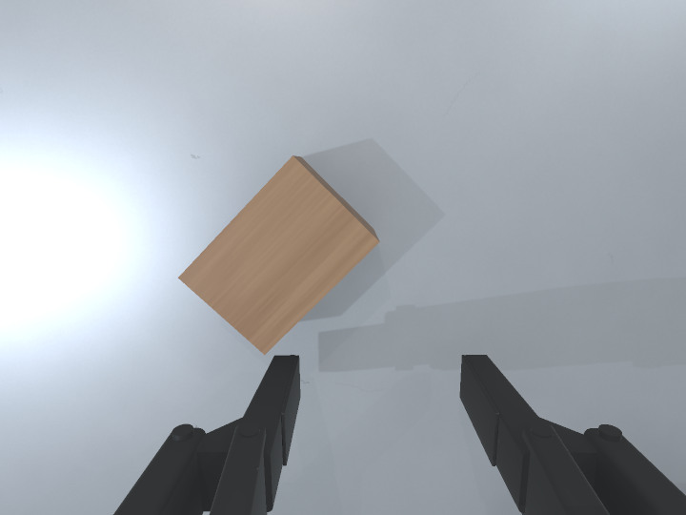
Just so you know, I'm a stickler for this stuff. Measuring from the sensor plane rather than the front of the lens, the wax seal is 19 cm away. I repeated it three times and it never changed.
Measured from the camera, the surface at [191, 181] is 15 cm away.
